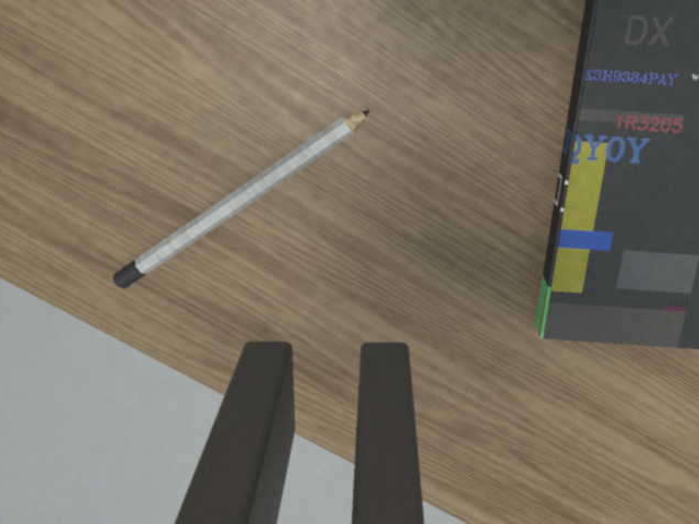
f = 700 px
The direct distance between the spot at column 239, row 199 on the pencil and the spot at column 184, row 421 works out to 45.1 inches.
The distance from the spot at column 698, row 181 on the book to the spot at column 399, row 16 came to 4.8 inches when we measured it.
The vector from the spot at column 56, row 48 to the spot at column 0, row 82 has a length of 1 inch.
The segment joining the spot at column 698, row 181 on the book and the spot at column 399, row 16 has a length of 4.8 inches.
